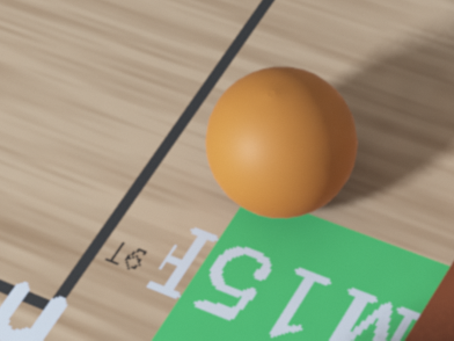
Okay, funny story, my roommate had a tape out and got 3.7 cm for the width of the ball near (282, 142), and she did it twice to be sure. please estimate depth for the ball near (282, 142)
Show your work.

Real span = 3.7 cm (given)
Edge pixels: (214, 108), (348, 175)
Apparent span = √((348 − 214)² + (175 − 108)²) = 150 px
Focal length ≈ 2220 px
Distance = focal length × real span ÷ apparent span = 2220 × 3.7 ÷ 150 = 54.8 cm
